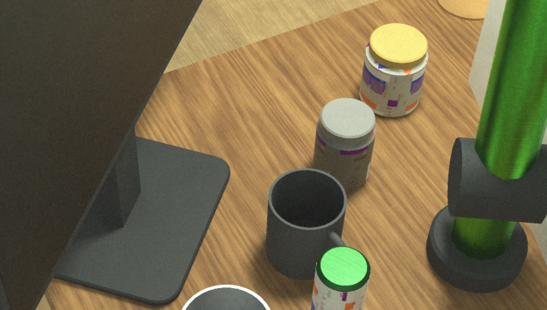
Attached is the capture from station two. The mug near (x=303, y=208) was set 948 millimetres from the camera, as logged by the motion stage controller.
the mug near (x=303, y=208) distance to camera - 948 millimetres
